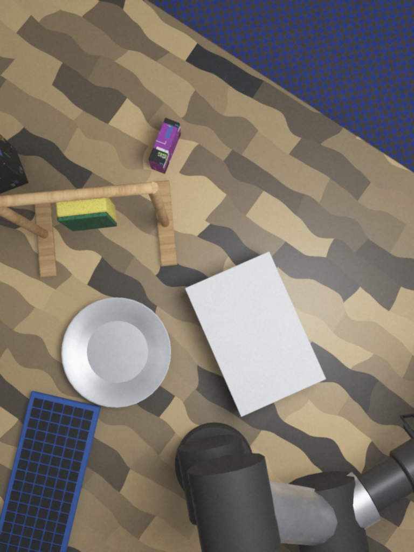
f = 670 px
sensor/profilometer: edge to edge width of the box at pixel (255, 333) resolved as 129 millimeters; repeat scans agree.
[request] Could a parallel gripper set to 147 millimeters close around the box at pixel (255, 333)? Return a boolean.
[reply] true
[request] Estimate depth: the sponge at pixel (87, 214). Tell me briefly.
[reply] 739 millimeters.
